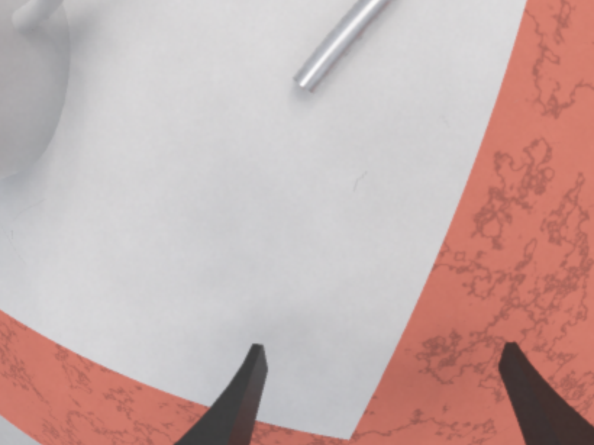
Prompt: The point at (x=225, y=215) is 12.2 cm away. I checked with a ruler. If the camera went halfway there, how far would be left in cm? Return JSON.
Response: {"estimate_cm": 6.1}

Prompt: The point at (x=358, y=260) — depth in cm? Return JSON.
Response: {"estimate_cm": 12.1}

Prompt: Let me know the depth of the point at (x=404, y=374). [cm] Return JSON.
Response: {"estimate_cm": 13.7}

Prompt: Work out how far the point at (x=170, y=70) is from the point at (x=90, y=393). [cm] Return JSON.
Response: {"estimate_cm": 19}

